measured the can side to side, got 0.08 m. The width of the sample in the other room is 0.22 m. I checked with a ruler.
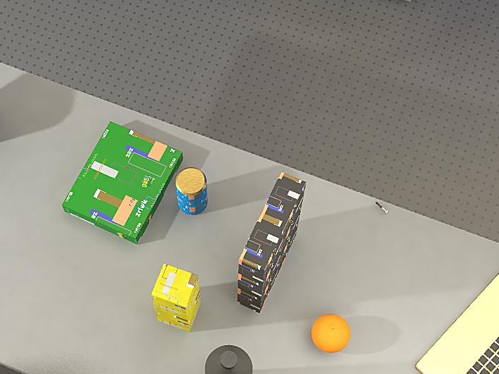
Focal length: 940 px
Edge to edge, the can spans 0.08 m.
